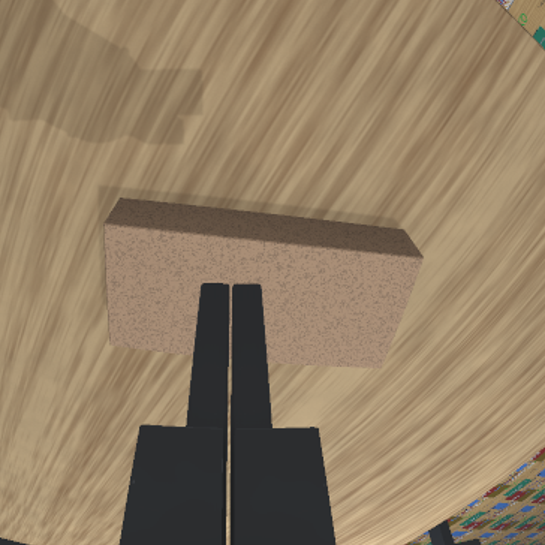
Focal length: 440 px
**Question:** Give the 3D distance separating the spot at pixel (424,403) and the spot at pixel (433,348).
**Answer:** The distance is about 3.1 inches.

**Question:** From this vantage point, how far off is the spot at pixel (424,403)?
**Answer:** Depth: 16.6 inches.

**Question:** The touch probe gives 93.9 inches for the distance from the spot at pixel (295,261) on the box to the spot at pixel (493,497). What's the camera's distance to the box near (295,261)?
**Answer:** Depth: 10.6 inches.

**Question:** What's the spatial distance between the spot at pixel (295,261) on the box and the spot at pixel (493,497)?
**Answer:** I'll go with the given 93.9 inches.

